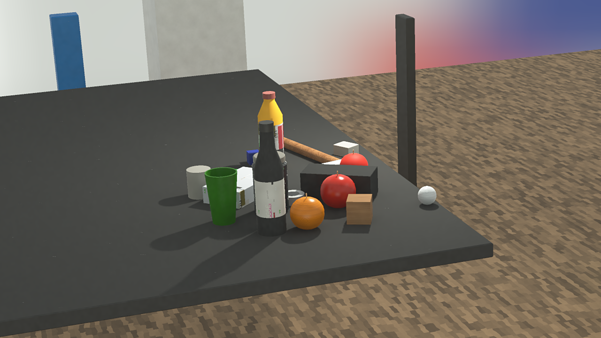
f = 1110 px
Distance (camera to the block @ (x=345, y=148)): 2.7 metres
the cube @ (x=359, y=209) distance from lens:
2.24 metres.
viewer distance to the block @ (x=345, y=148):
2.7 metres.
